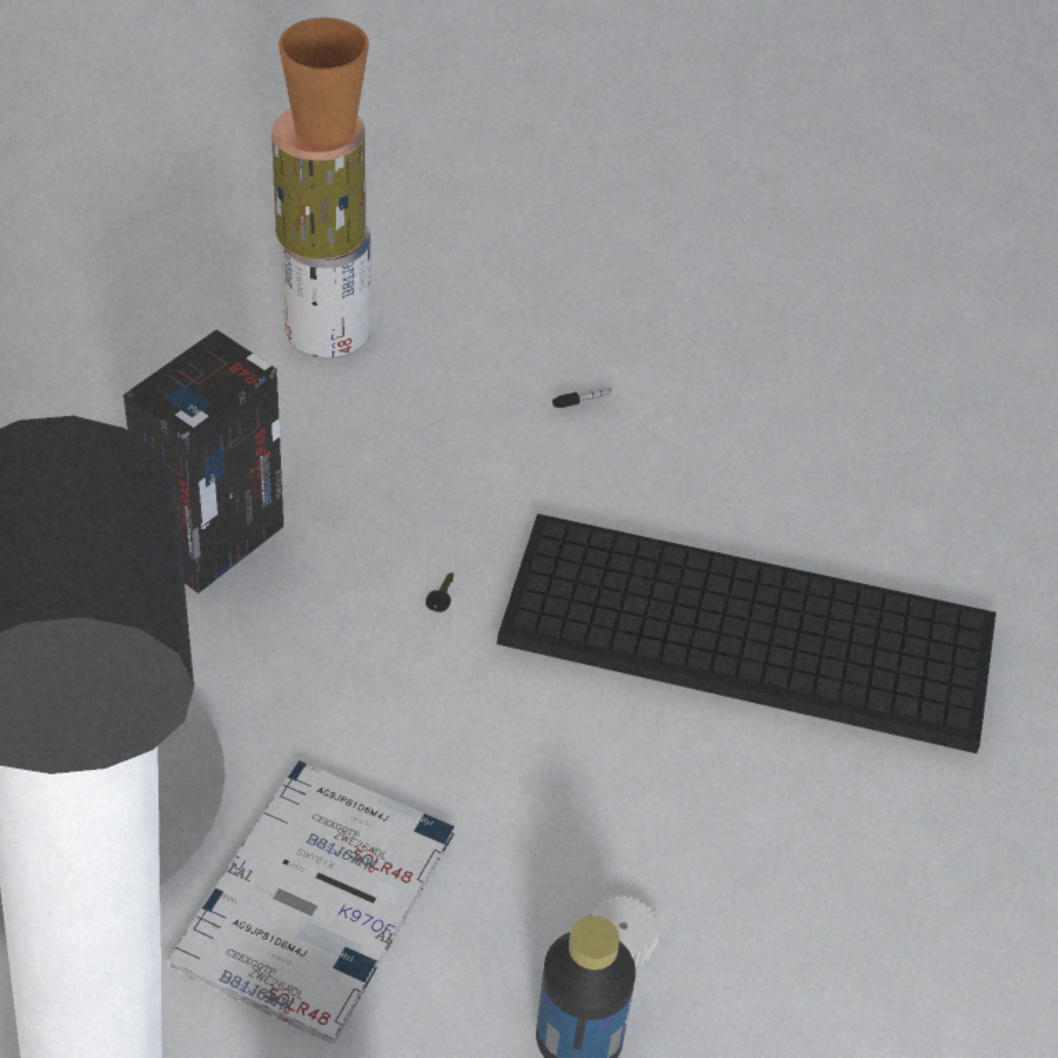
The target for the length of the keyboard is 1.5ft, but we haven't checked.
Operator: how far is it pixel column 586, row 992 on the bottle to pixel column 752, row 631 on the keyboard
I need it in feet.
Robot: About 1.3ft.
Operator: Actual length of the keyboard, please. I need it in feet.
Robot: About 1.2ft.
